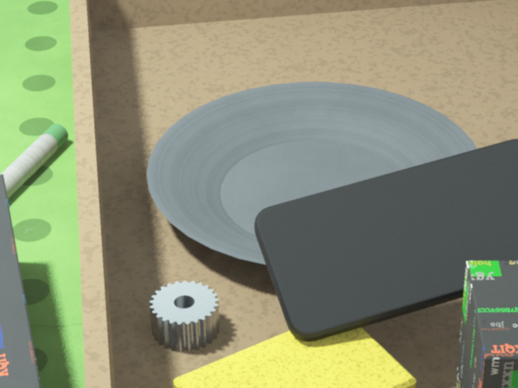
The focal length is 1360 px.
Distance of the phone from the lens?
65.3 cm
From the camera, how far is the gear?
67.2 cm
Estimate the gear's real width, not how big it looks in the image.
3.3 cm
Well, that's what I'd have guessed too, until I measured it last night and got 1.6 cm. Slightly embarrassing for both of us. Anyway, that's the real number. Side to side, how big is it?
1.6 cm
